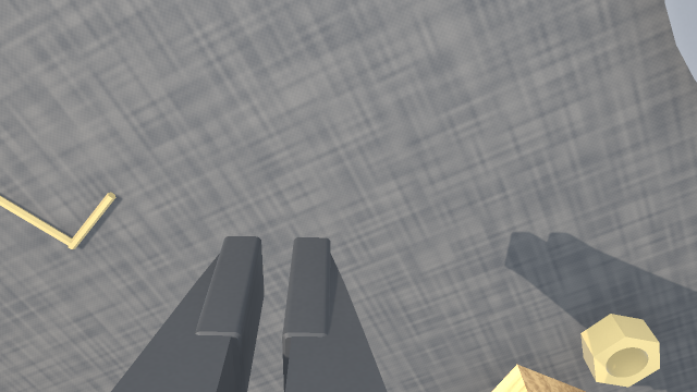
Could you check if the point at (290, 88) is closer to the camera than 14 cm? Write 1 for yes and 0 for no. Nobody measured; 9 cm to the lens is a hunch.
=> 0
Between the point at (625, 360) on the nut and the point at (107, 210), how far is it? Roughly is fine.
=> 22 cm
